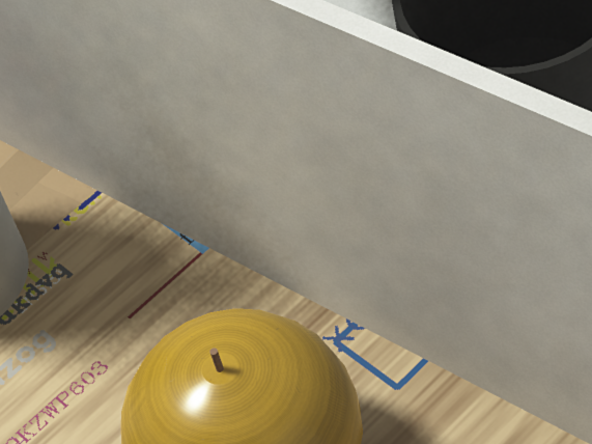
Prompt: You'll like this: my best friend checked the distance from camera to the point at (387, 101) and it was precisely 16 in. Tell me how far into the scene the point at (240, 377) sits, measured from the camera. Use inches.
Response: 17 in

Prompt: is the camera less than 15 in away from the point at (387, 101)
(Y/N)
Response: N

